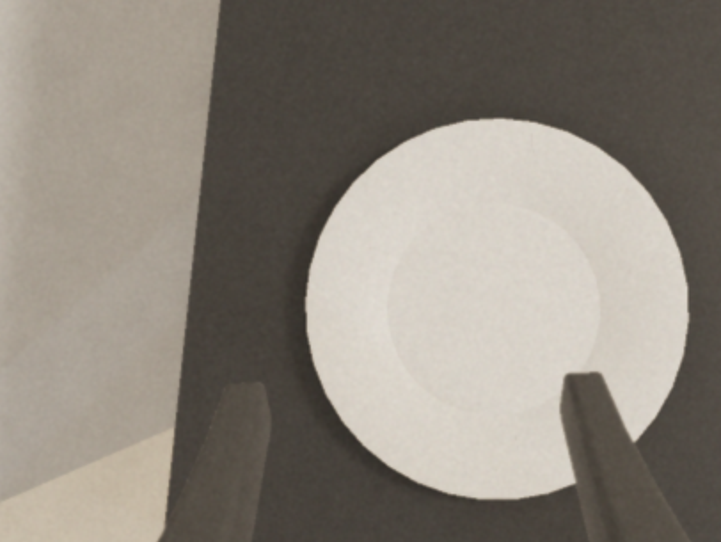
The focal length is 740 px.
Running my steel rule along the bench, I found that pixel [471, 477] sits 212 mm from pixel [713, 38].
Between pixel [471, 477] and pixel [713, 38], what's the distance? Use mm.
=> 212 mm.
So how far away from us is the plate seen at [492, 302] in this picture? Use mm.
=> Around 317 mm.
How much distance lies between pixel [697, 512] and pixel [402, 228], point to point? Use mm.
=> Around 176 mm.
